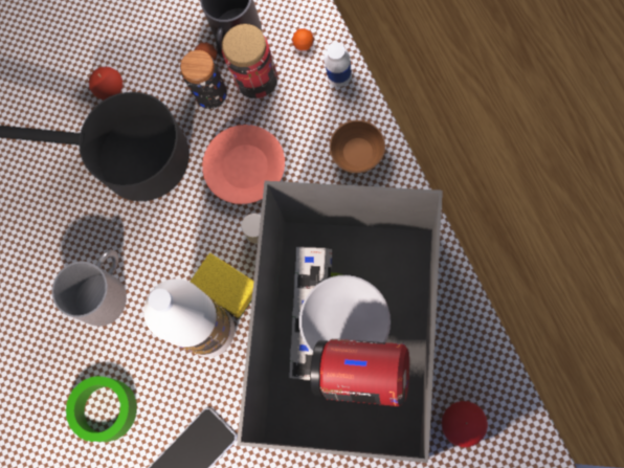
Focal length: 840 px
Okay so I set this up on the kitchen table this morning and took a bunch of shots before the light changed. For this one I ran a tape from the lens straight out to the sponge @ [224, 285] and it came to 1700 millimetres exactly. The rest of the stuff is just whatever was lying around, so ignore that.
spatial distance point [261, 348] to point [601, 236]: 1559 millimetres.
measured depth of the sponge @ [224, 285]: 1700 millimetres.
